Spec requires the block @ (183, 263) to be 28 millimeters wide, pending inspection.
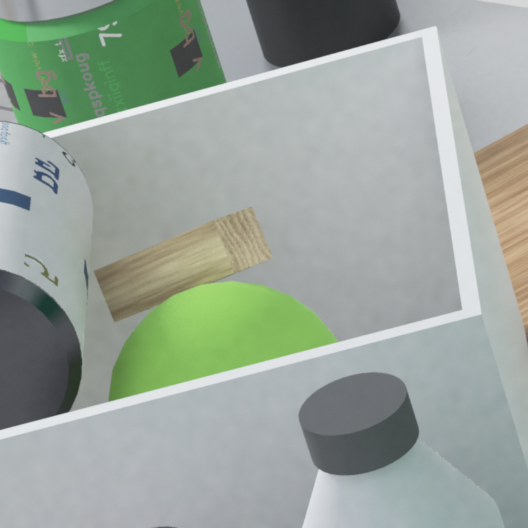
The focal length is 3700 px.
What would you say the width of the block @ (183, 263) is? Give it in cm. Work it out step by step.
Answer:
Distance from the camera ≈ 117.5 cm
Edges: (172, 237), (192, 287)
Size in the image = √((192 - 172)² + (287 - 237)²) = 54 px
Real size = distance from the camera · size in the image / focal length = 117.5 · 54 / 3700 = 1.7 cm
